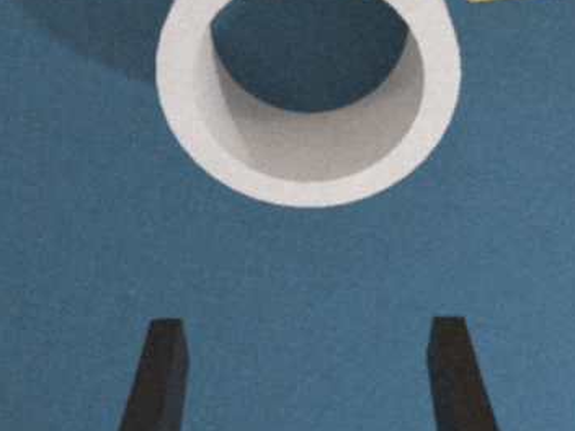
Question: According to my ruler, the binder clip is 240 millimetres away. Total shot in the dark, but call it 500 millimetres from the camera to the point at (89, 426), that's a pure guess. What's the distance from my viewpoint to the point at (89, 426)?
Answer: 441 millimetres.

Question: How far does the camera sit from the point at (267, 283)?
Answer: 353 millimetres.

